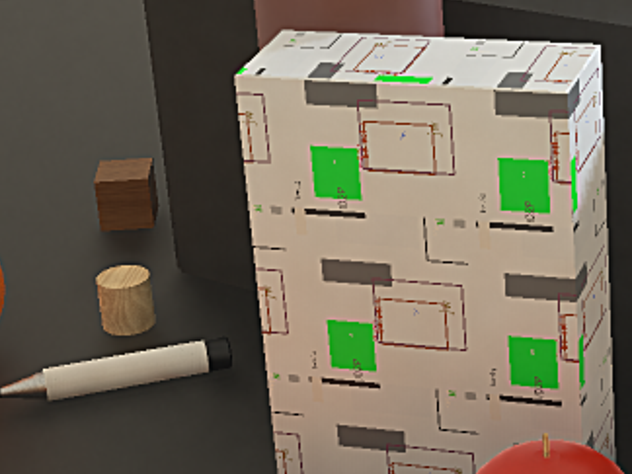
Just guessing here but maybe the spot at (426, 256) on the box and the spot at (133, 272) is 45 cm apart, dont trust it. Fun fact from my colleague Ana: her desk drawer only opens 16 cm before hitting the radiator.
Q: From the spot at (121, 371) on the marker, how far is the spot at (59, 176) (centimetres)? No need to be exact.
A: 30
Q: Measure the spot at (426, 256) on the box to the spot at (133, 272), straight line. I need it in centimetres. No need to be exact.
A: 29
